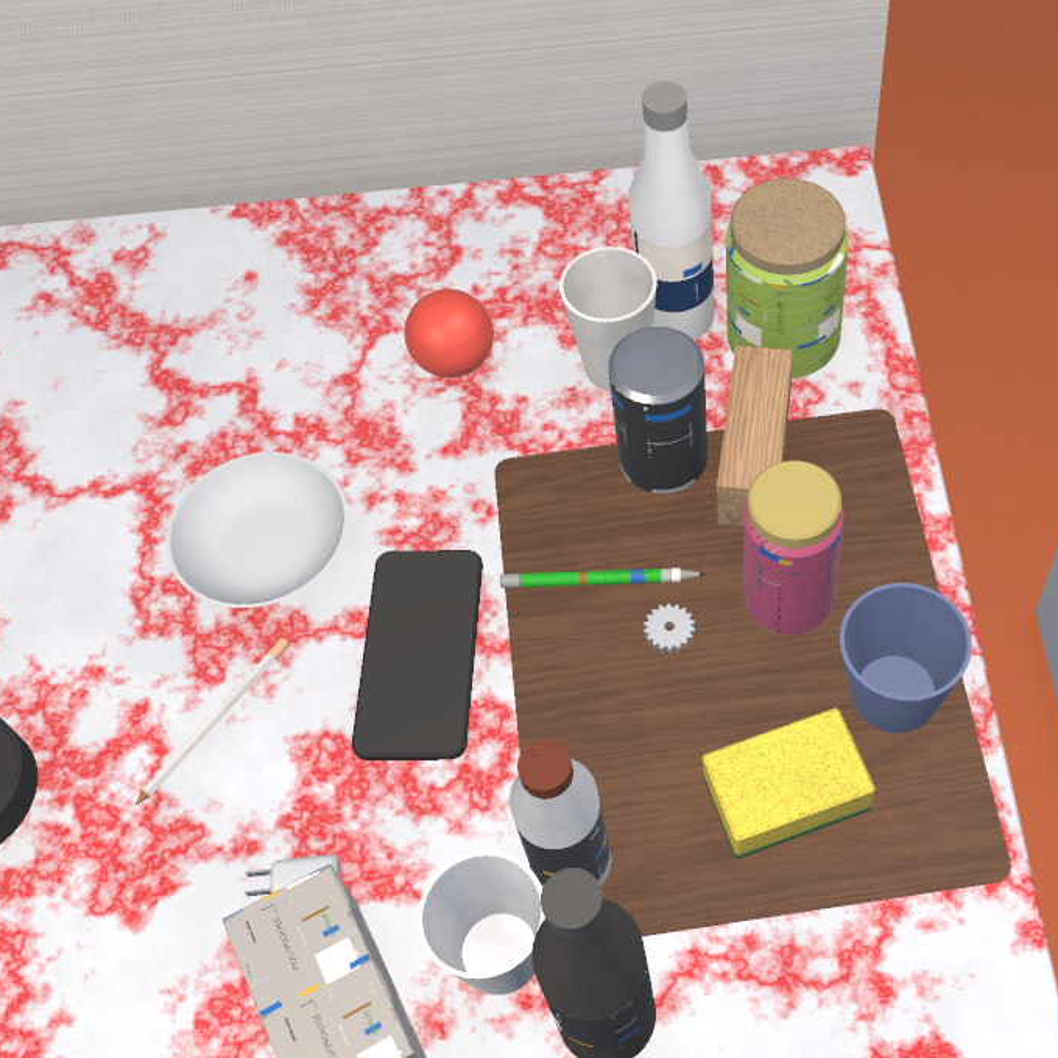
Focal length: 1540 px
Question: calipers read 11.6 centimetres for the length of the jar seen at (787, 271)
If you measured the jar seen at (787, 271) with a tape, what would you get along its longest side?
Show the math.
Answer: Real size: about 11.6 cm (given)
There's nothing to calculate: the length is 11.6 cm.
